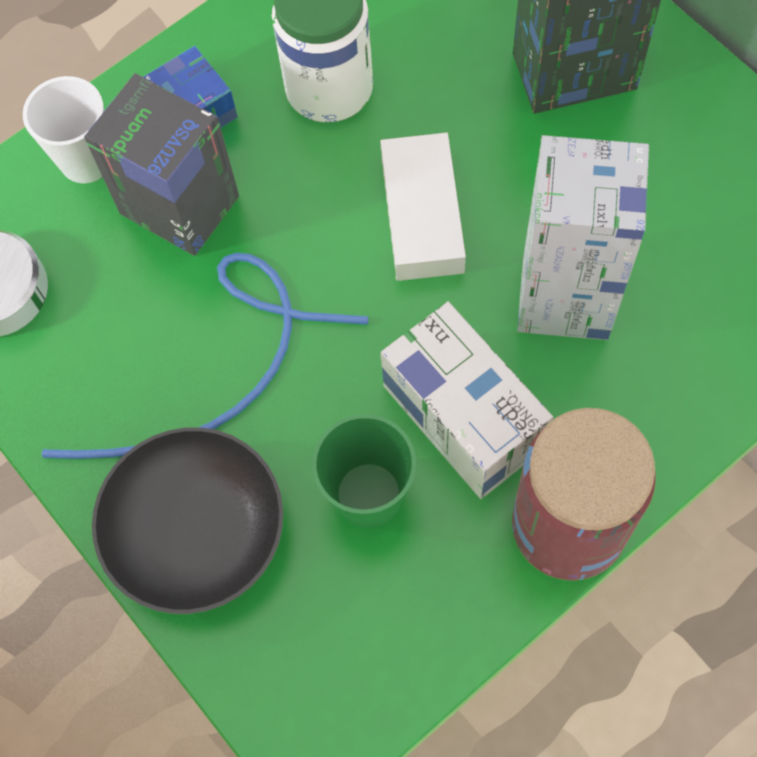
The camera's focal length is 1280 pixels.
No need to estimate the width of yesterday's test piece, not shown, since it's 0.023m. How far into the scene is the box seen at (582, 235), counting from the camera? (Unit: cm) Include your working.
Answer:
Actual size ≈ 7.7 cm
Opposite edges: (527, 233), (640, 243)
Apparent size = √((640 - 527)² + (243 - 233)²) = 113 px
Distance from the camera = focal length × actual size / apparent size = 1280 × 7.7 / 113 = 87.2 cm
